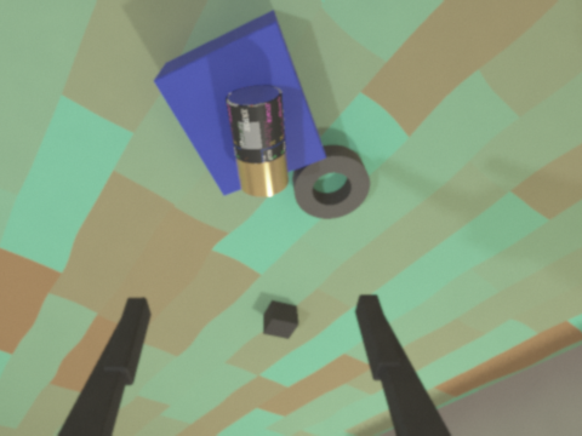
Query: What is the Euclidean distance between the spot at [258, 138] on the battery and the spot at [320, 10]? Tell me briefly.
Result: They're about 0.099 m apart.
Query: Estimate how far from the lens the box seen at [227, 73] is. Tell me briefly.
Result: About 0.215 m from the camera.
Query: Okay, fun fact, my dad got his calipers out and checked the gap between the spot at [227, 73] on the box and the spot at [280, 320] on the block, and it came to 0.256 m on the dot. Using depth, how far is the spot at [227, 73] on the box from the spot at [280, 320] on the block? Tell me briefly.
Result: 0.256 m, going by the figure you gave.
